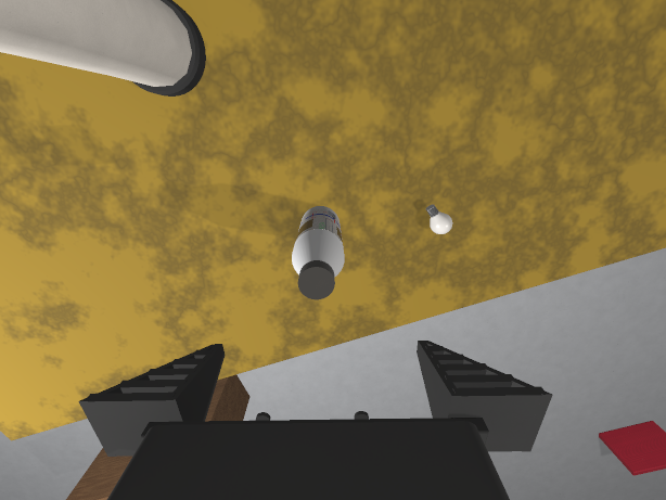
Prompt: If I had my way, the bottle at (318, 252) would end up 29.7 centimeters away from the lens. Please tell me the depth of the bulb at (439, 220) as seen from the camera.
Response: 36.7 centimeters

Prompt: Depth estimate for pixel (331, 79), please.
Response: 32.9 centimeters

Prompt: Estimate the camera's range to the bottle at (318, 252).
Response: 25.7 centimeters

